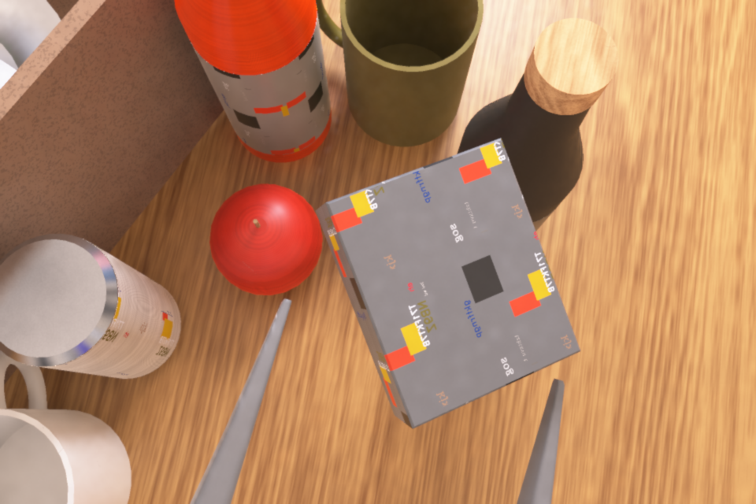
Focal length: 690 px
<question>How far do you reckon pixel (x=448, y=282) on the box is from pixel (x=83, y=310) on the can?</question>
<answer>19.3cm</answer>
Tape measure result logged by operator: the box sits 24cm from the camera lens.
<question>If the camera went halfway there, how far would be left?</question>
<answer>12cm</answer>
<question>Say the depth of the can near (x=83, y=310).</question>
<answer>33.6cm</answer>
